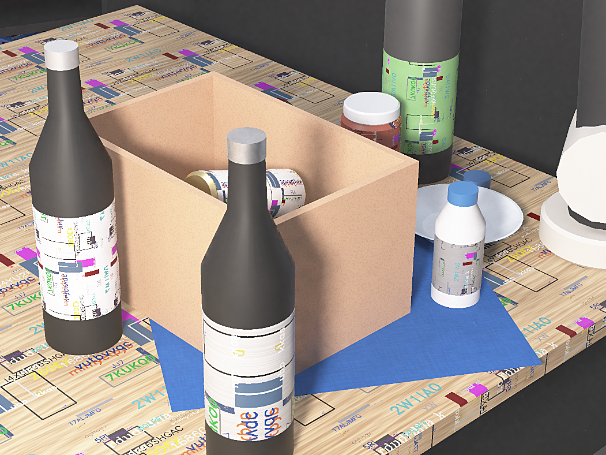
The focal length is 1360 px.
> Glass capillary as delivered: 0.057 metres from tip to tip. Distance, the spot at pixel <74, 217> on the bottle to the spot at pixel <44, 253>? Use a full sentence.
As the crow flies, the spot at pixel <74, 217> on the bottle to the spot at pixel <44, 253> is 0.05 metres.
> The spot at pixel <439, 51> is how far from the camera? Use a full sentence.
The distance from the camera to the spot at pixel <439, 51> is 1.54 metres.
